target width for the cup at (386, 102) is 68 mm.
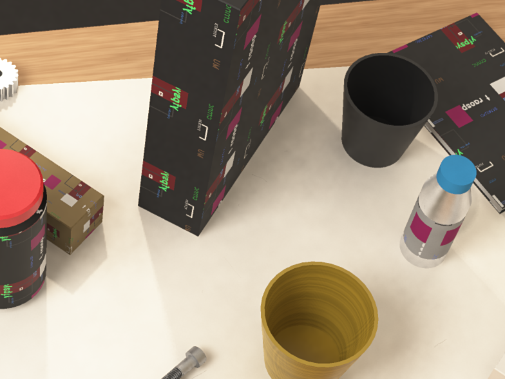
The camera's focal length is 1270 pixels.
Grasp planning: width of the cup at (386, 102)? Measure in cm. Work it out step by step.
Distance ≈ 111.1 cm
Opposite edges: (342, 108), (432, 112)
Size in pixels = √((432 - 342)² + (112 - 108)²) = 90 px
Real size = distance × size in pixels / focal length = 111.1 × 90 / 1270 = 7.9 cm
